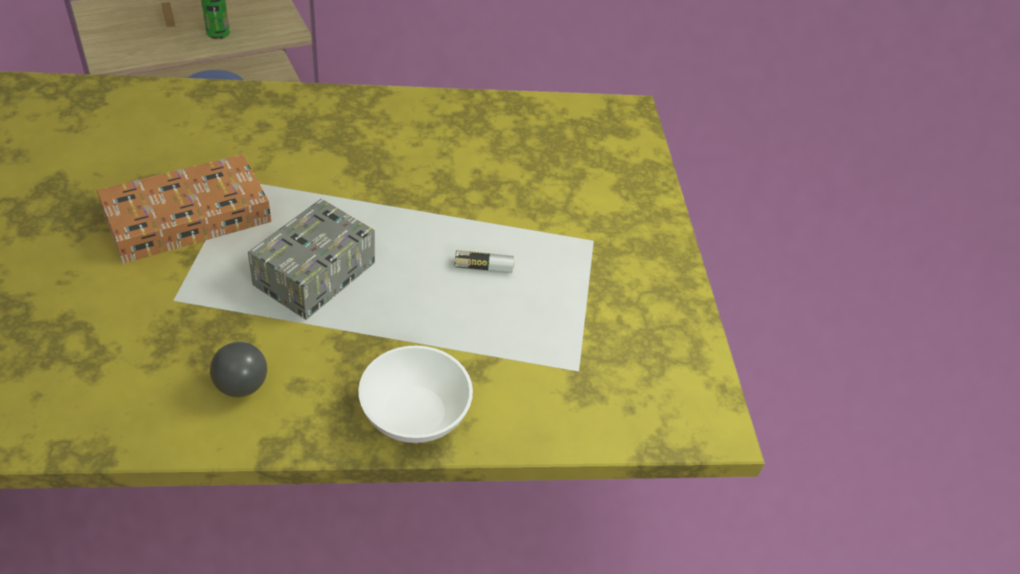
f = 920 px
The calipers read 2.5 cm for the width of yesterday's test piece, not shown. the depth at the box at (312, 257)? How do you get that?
Physical span ≈ 13.2 cm
Edges: (267, 294), (357, 219)
Apparent span = √((357 - 267)² + (294 - 219)²) = 117 px
Depth = focal length · physical span / apparent span = 920 · 13.2 / 117 = 103.8 cm
